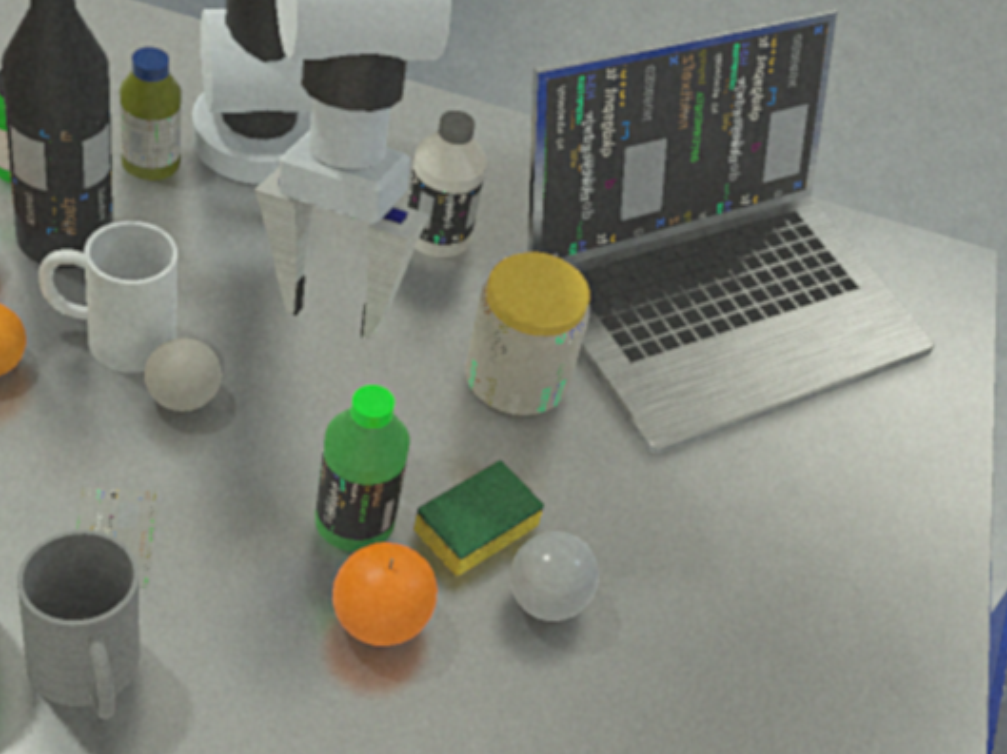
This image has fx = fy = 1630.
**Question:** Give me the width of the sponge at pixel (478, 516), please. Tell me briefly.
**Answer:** Close to 2.4 in.

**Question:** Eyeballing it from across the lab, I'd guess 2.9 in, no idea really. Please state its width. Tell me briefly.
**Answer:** roughly 2.4 in

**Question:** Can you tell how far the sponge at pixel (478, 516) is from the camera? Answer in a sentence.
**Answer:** It's about 49.3 in away.

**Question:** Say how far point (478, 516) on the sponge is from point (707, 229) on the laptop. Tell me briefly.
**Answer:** About 16.9 in.

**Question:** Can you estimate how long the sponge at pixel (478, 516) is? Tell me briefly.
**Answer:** Approximately 3.5 in.

